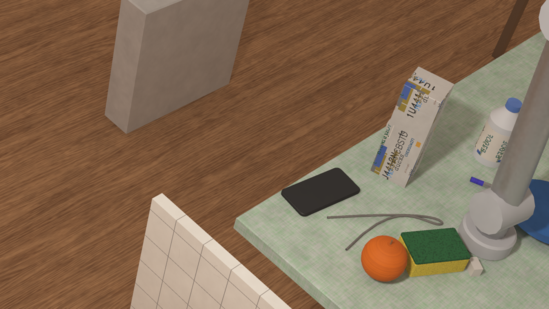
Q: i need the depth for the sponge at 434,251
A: Roughly 1.77 m.
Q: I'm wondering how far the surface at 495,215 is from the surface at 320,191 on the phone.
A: I'd say 0.31 m.
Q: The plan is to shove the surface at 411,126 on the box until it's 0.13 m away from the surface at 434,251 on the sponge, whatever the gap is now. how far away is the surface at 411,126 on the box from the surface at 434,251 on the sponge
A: I'd say 0.23 m.
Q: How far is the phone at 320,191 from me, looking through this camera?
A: Roughly 1.86 m.
